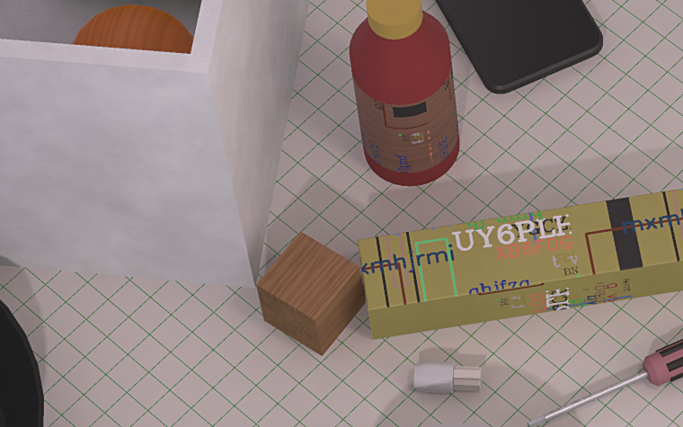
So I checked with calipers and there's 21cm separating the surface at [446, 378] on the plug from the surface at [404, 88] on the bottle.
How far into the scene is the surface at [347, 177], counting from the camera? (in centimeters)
Relative to the camera, the surface at [347, 177] sits at a depth of 240cm.

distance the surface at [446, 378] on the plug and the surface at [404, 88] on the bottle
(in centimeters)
Between the surface at [446, 378] on the plug and the surface at [404, 88] on the bottle, the distance is 21cm.

